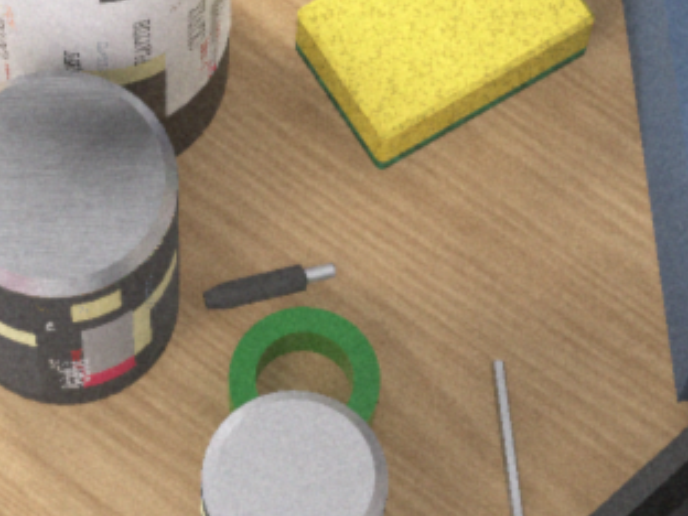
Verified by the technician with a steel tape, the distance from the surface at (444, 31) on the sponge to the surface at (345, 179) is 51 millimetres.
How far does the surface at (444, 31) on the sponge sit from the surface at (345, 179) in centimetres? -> 5.1
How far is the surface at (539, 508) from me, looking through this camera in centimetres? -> 91.5
